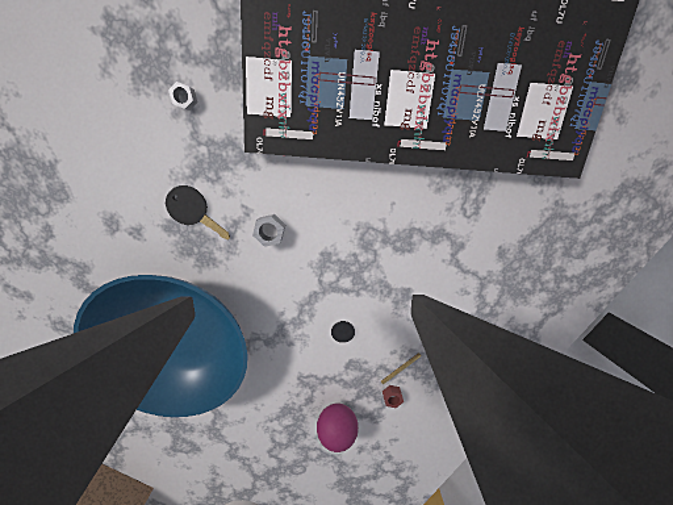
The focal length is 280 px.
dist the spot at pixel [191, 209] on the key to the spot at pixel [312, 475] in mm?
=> 279 mm
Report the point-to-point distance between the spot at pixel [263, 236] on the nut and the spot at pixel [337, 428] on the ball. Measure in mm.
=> 162 mm
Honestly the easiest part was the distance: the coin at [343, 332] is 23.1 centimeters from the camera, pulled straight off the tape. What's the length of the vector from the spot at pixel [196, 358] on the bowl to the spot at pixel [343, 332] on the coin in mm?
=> 123 mm
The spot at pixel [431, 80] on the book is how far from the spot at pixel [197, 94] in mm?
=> 142 mm
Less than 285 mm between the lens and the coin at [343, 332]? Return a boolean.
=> true
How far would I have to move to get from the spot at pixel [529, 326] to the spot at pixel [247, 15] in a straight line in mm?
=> 292 mm
